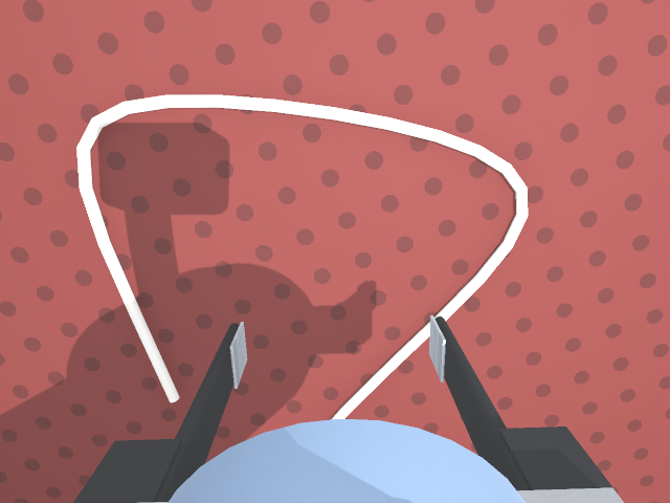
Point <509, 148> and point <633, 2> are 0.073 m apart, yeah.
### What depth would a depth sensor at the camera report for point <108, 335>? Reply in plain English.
The depth of point <108, 335> is 0.219 m.

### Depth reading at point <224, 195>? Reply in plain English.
The range from the camera to point <224, 195> is 0.199 m.

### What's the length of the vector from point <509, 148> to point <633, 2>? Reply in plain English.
The distance from point <509, 148> to point <633, 2> is 0.073 m.

